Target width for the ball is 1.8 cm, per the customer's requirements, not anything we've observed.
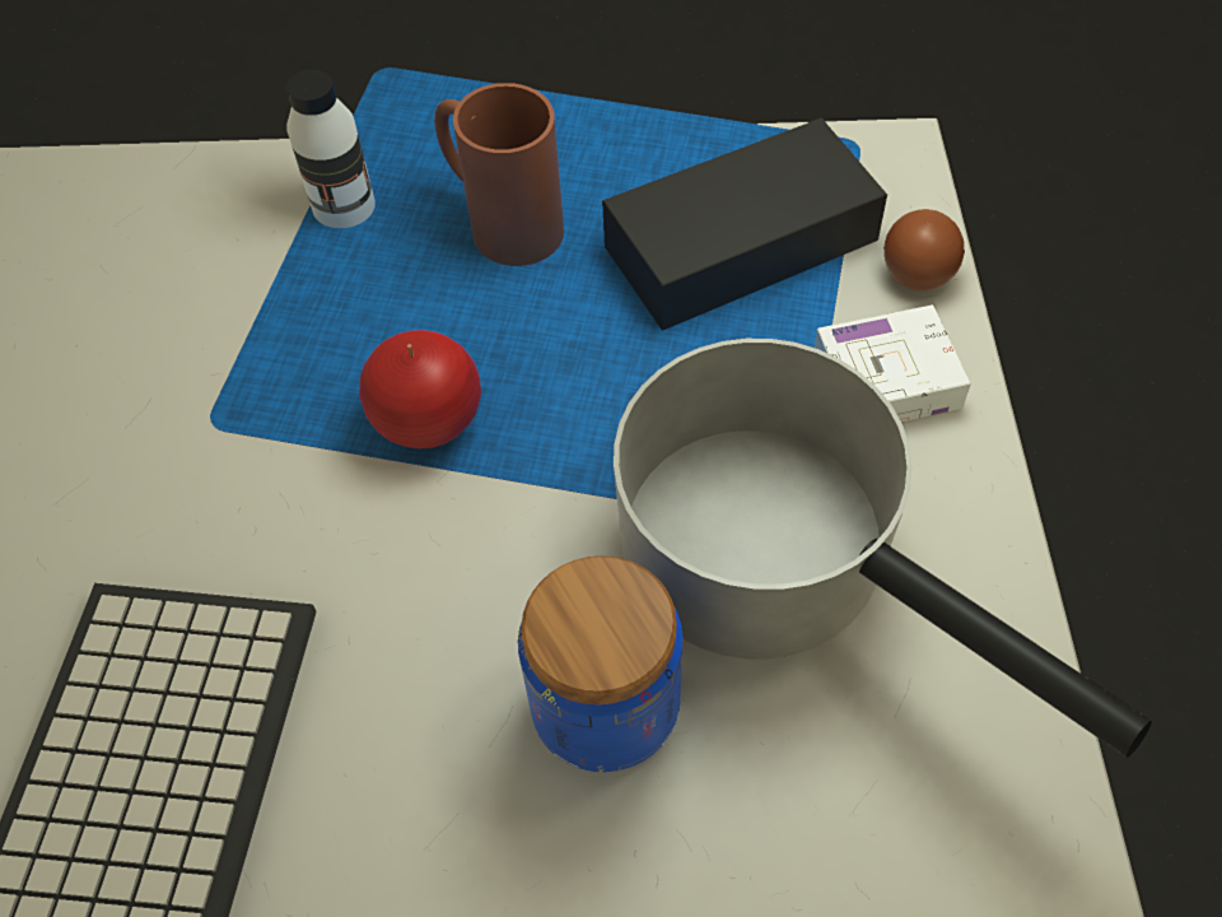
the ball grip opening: 5.5 cm
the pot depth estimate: 83.1 cm
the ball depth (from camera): 89.6 cm
